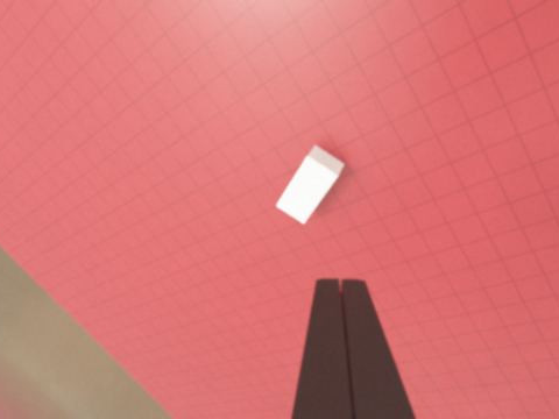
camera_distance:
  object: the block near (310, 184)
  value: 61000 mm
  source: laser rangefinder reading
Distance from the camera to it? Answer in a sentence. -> I think there's been a mix-up: it looks like 225 mm, not 61000 mm.
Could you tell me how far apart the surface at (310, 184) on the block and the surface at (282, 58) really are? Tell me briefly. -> Roughly 65 mm in a straight line.
